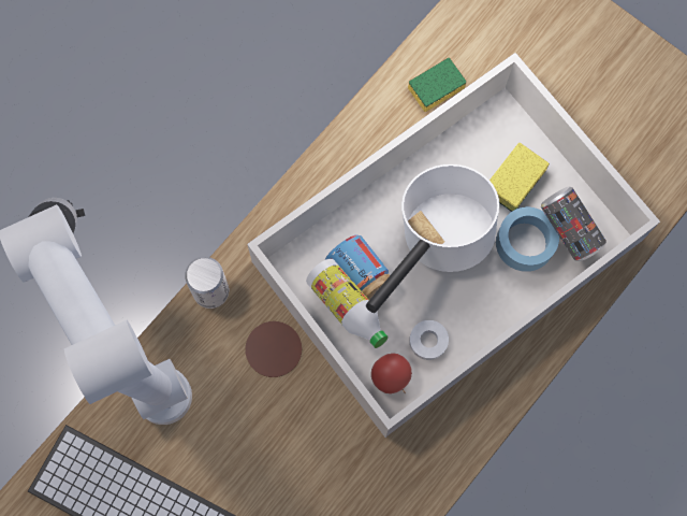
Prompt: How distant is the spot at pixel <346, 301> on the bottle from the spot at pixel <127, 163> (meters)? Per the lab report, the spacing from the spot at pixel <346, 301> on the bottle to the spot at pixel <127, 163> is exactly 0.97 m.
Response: 0.97 meters

